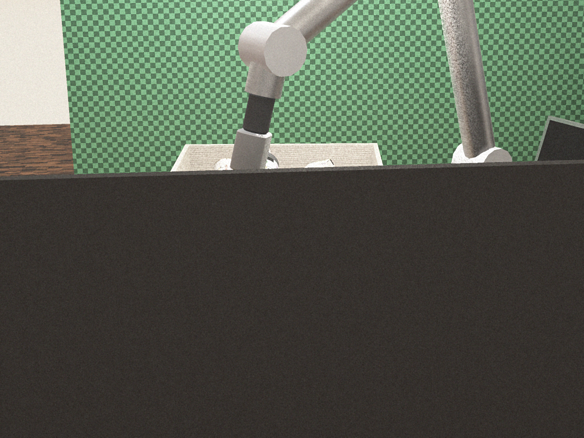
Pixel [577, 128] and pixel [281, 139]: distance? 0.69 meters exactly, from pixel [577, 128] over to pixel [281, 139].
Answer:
0.69 meters.
